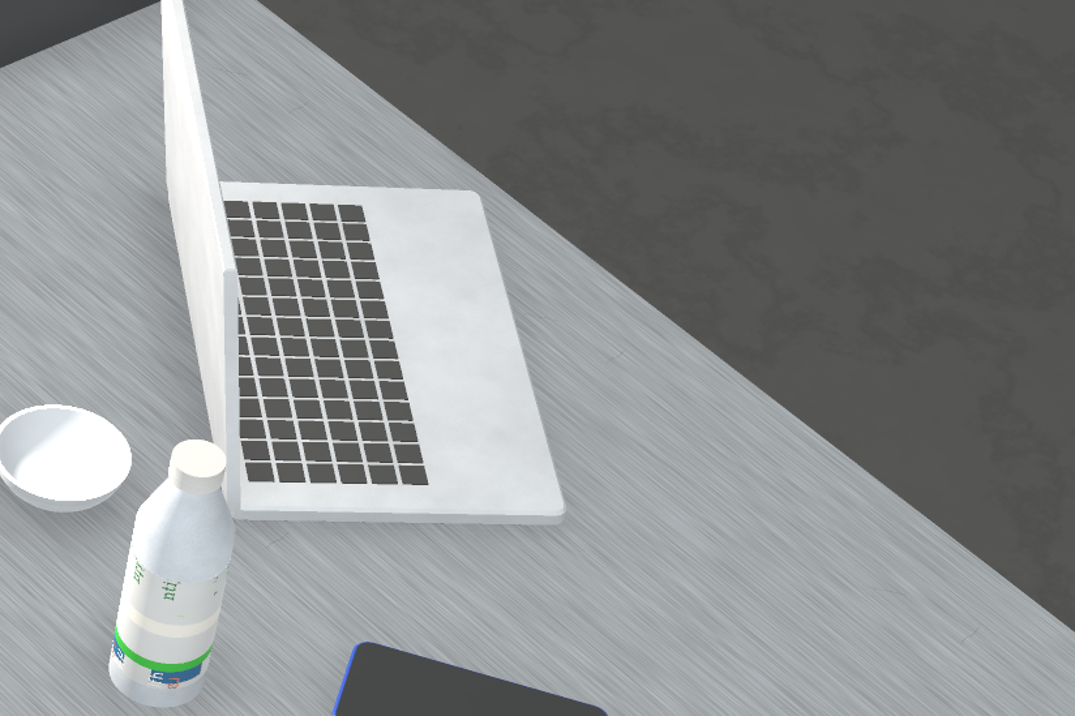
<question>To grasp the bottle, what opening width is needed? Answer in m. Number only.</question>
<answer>0.05</answer>
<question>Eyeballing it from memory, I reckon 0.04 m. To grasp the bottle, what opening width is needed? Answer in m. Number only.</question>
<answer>0.05</answer>
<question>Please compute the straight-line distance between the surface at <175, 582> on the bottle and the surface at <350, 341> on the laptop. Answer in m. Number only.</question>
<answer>0.35</answer>
